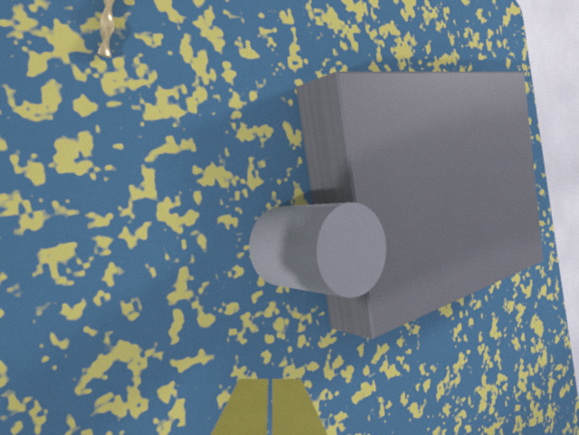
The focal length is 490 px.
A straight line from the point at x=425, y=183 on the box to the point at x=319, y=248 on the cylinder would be 74 mm long.
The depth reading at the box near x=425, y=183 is 201 mm.
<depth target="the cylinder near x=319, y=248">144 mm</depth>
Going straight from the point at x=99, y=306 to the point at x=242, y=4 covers 113 mm.
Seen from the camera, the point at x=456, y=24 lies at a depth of 248 mm.
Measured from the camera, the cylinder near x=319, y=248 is 144 mm away.
